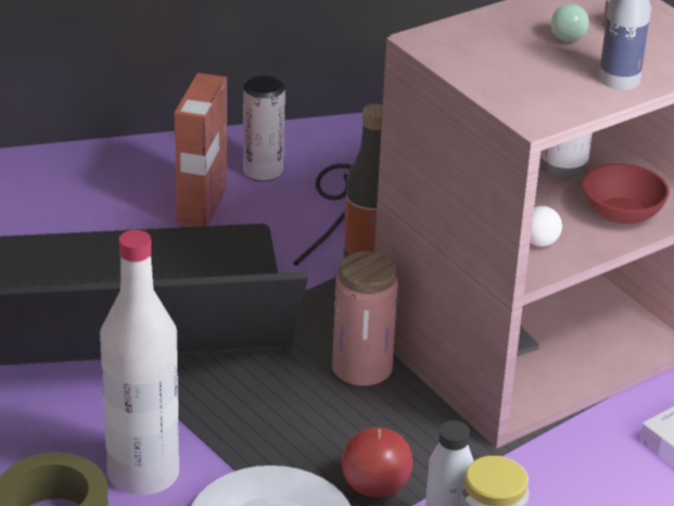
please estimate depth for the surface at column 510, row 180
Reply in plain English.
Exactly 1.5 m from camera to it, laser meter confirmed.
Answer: The camera sees the surface at column 510, row 180 at a depth of 1.5 m.
